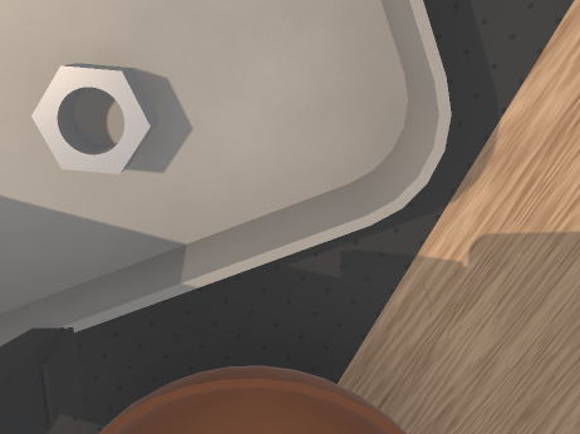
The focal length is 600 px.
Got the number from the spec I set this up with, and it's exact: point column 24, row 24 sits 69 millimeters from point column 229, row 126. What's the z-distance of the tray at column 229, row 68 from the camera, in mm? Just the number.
184
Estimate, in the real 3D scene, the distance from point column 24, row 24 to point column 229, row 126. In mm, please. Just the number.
69
